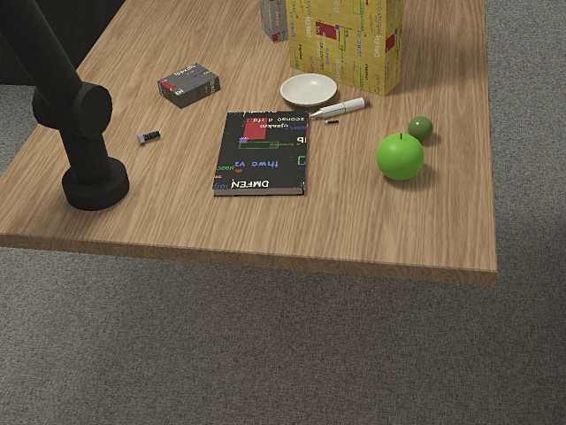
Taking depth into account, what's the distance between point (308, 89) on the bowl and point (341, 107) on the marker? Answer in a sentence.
The straight-line distance between point (308, 89) on the bowl and point (341, 107) on the marker is 0.094 metres.

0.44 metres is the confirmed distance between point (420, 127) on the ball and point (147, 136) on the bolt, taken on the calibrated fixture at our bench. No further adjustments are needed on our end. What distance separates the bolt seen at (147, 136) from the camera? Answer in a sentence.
The bolt seen at (147, 136) has a depth from the camera of 1.23 metres.

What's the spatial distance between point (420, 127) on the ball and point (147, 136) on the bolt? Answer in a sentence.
The direct distance between point (420, 127) on the ball and point (147, 136) on the bolt works out to 0.44 metres.

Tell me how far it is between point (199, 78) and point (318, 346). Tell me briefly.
The Euclidean distance from point (199, 78) to point (318, 346) measures 0.764 metres.

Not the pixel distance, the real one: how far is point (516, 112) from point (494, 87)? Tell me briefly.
The 3D distance between point (516, 112) and point (494, 87) comes to 0.163 metres.

